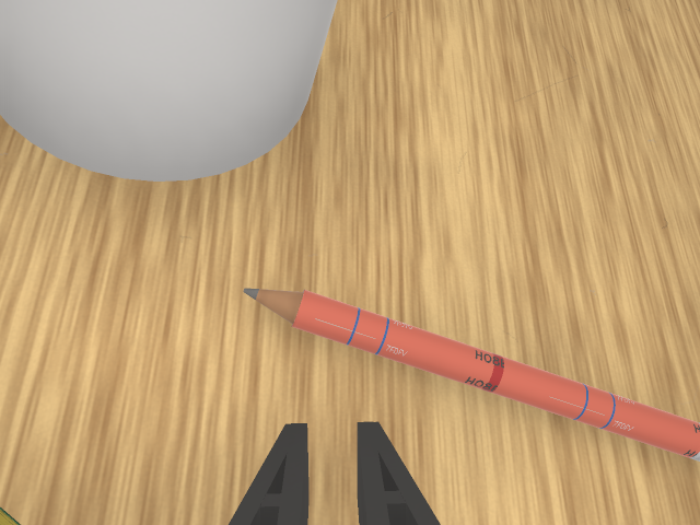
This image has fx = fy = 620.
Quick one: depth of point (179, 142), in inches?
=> 5.4 inches
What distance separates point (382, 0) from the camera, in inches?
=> 8 inches
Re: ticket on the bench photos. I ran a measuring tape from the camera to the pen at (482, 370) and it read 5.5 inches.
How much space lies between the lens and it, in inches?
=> 5.5 inches
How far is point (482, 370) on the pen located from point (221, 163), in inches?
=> 3.1 inches
